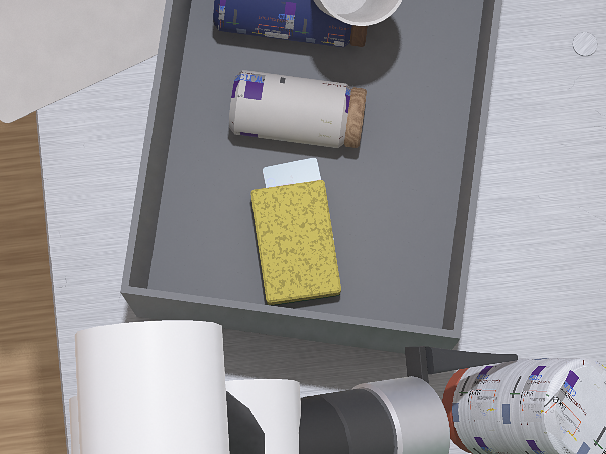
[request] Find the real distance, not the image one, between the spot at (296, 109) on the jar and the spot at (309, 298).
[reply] 0.18 metres
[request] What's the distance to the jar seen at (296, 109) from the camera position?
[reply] 1.77 metres
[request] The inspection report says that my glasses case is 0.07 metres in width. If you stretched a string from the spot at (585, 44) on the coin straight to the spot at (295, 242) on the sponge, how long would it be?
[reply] 0.35 metres
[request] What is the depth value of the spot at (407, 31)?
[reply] 1.85 metres
